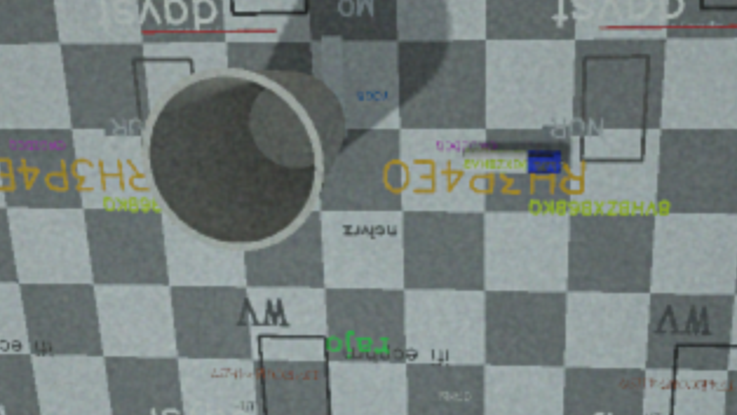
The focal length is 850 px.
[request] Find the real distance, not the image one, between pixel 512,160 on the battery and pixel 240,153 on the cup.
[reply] 12.1 centimetres.
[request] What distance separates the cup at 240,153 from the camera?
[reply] 38.4 centimetres.
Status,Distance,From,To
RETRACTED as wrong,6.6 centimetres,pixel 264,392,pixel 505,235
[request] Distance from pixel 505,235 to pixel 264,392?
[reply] 14.9 centimetres.
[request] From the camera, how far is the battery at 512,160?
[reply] 37.6 centimetres.
